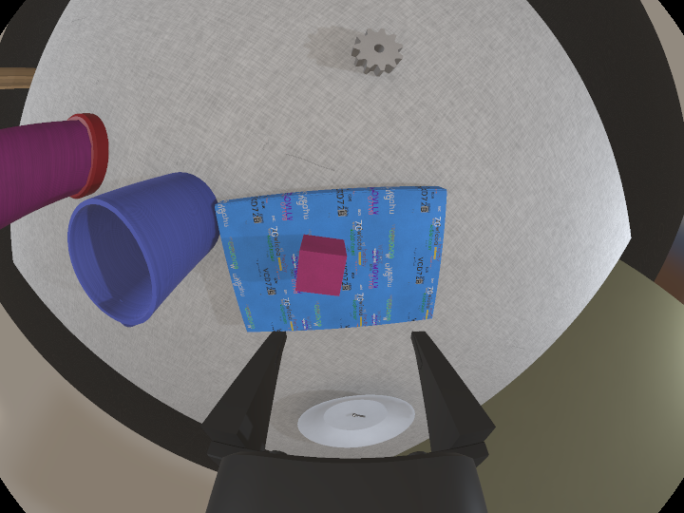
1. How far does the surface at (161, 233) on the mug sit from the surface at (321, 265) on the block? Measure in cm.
10.2 cm
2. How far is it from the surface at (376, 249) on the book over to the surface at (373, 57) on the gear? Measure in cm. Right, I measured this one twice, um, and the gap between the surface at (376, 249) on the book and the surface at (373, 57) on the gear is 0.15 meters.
15 cm
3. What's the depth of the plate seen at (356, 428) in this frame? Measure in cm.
34.5 cm
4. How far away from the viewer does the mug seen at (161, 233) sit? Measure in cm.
11.8 cm
